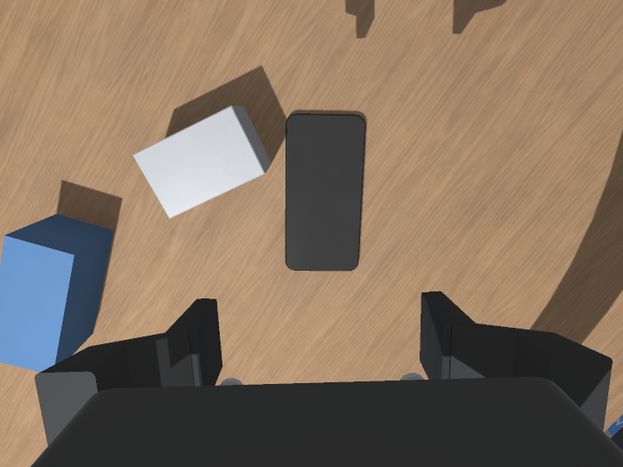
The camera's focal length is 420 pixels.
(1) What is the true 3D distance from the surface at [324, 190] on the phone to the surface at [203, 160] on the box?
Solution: 0.117 m
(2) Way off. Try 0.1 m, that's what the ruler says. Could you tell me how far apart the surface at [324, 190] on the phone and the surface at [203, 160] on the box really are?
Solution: 0.1 m
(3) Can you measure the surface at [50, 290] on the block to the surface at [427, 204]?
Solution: 0.286 m
